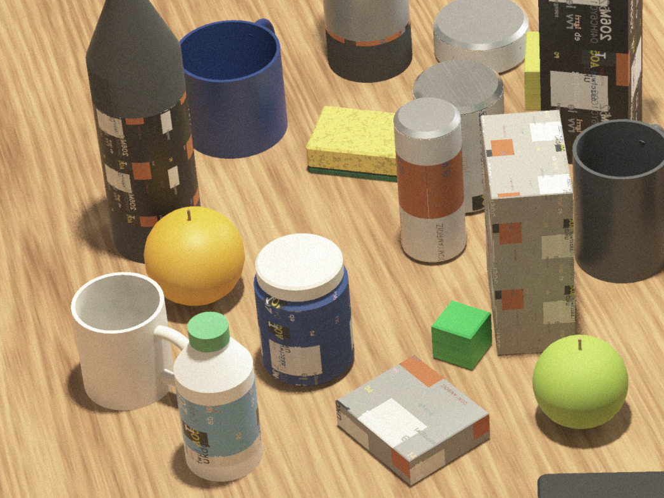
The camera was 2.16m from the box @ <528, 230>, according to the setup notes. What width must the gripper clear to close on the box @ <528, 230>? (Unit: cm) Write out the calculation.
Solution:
Depth: about 216.0 cm (your figure)
Endpoints: (486, 234), (573, 230)
Size in the image = sqrt((573 - 486)^2 + (234 - 230)^2) = 87 px
Focal length: about 2710 px
Real size = depth * size in the image / focal length = 216.0 * 87 / 2710 = 6.9 cm
